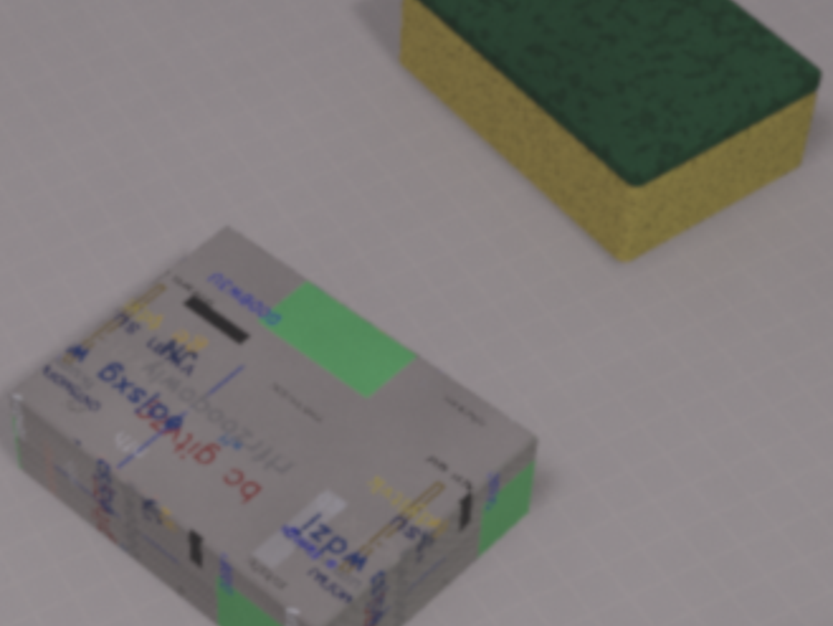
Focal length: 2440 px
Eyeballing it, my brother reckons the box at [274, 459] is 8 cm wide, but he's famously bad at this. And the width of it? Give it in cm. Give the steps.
Distance: about 52.8 cm
Edges: (108, 316), (445, 585)
Span in pixels = sqrt((445 - 108)^2 + (585 - 316)^2) = 431 px
Real span = distance * span in pixels / focal length = 52.8 * 431 / 2440 = 9.3 cm
